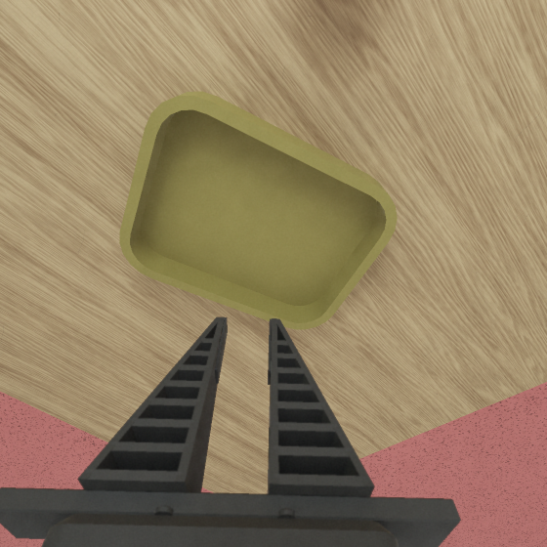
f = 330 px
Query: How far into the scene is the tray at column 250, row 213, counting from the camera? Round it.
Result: 26 centimeters
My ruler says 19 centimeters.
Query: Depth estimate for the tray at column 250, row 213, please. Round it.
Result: 19 centimeters
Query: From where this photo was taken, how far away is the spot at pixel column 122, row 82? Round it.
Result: 16 centimeters
